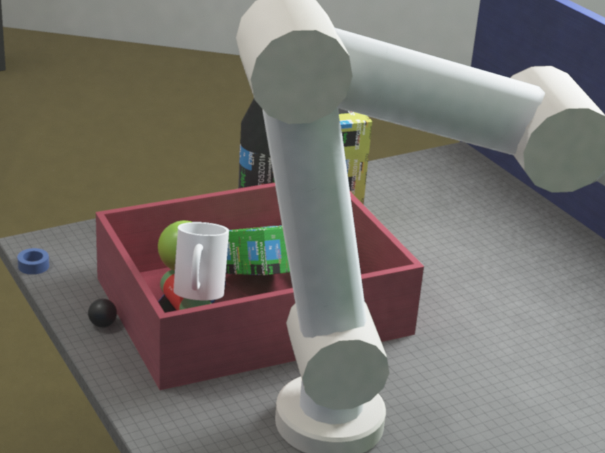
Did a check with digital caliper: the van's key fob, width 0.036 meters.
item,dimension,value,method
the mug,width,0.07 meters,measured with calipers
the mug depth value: 1.71 meters
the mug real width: 0.07 meters
